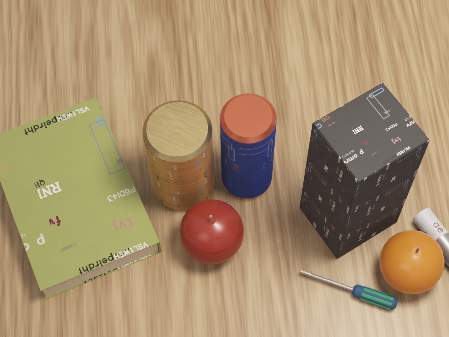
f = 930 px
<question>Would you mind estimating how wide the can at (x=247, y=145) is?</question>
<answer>5 centimetres</answer>
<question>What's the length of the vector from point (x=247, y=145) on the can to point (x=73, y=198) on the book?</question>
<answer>20 centimetres</answer>
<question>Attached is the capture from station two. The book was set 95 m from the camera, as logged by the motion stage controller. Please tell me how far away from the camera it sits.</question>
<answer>About 95 centimetres, going by the photo. Is 95 m a typo?</answer>
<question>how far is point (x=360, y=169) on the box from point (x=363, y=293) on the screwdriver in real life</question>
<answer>18 centimetres</answer>
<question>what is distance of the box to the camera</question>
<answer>79 centimetres</answer>
